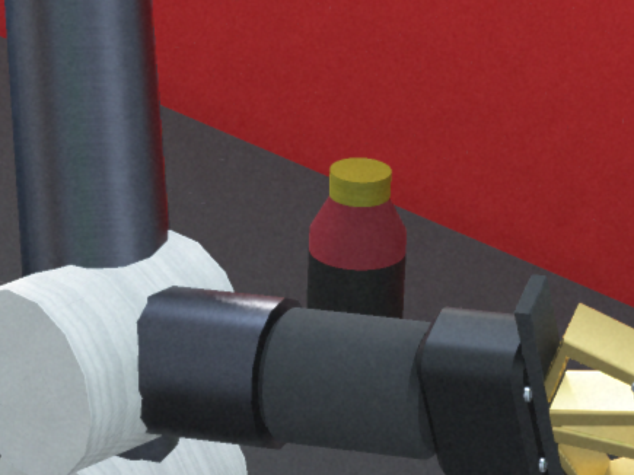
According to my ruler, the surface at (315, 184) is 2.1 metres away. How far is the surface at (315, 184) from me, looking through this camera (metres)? 2.1 metres, going by the figure you gave.
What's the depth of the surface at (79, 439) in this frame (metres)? Depth: 1.3 metres.
